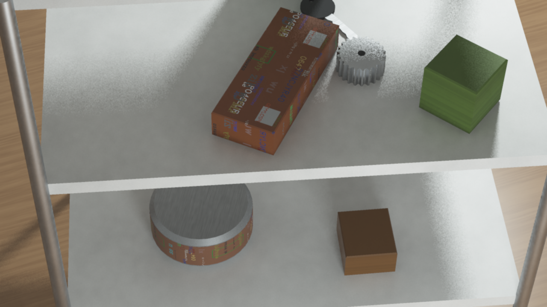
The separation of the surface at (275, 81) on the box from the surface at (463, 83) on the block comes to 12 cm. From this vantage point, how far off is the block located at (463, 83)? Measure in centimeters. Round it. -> 83
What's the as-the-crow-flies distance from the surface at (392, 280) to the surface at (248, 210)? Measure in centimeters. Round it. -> 12
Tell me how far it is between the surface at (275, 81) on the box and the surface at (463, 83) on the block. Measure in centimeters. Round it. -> 12
